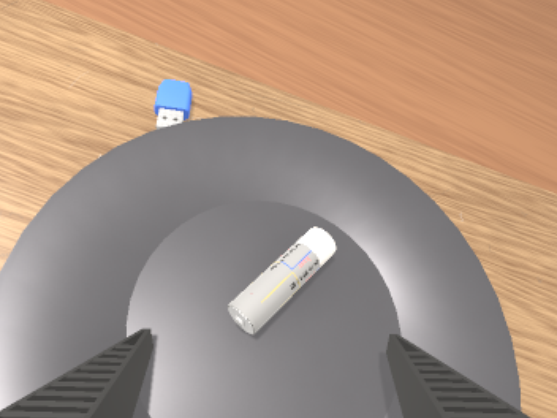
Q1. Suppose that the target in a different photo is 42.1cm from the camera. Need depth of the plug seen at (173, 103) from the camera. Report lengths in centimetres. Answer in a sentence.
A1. Along the camera's viewing axis, the plug seen at (173, 103) is 18.5cm out.

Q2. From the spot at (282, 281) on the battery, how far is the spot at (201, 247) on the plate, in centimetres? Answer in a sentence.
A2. Measured in 3D, the distance from the spot at (282, 281) on the battery to the spot at (201, 247) on the plate is 3.8cm.

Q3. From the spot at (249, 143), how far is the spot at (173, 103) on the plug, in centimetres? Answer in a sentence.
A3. The 3D distance between the spot at (173, 103) on the plug and the spot at (249, 143) comes to 4.5cm.

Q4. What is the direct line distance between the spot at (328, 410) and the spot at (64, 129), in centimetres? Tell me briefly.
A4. Straight-line distance, the spot at (328, 410) to the spot at (64, 129): 16.8cm.

